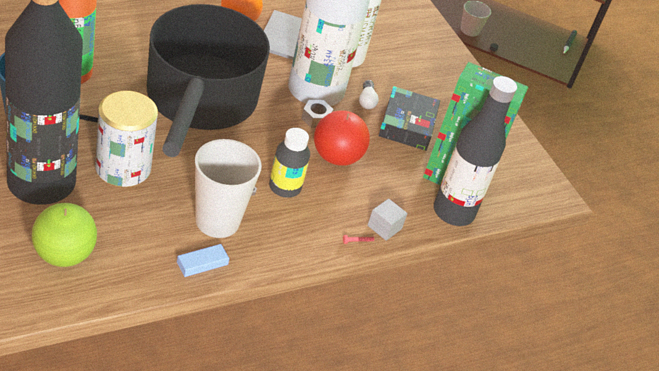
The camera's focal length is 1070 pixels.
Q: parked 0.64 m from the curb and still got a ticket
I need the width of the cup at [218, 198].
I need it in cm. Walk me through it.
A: Distance from the camera ~ 131.0 cm
Opposite edges: (195, 188), (253, 188)
Size in the image = 253 - 195 = 58 px
Physical size = distance from the camera * size in the image / focal length = 131.0 * 58 / 1070 = 7.1 cm
